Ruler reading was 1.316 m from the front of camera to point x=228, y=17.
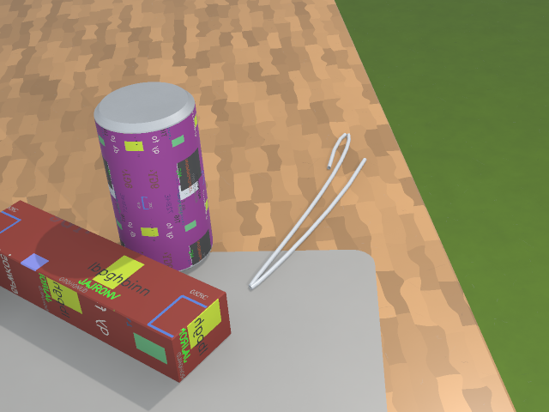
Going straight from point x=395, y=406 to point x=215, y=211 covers 0.318 m.
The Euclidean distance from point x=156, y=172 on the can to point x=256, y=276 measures 0.14 m.
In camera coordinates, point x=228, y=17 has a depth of 1.316 m.
